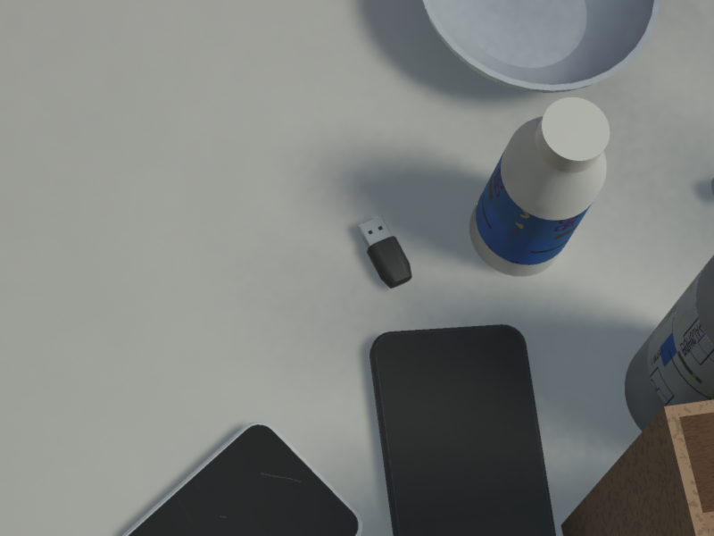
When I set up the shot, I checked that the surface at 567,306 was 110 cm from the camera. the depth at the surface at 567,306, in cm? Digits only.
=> 110
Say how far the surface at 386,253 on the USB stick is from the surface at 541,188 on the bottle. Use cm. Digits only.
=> 9.2
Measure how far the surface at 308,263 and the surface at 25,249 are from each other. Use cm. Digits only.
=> 12.5
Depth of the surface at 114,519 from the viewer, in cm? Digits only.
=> 103
